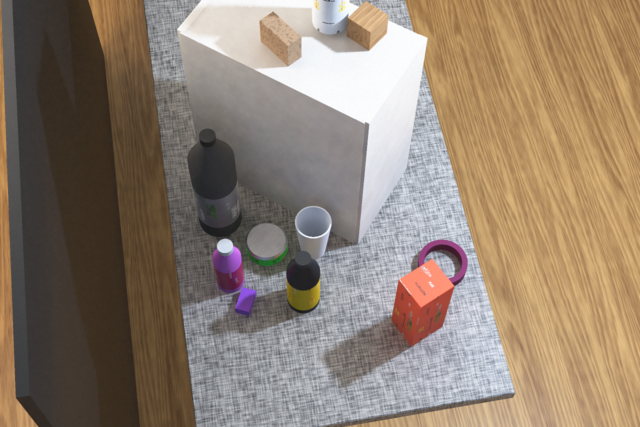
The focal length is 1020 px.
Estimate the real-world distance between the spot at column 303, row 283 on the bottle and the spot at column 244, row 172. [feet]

1 foot

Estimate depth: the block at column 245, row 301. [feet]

7 feet

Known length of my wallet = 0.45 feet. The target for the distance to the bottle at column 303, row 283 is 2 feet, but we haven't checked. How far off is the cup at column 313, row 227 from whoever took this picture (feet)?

7 feet

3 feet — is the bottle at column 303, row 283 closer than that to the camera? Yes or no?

No

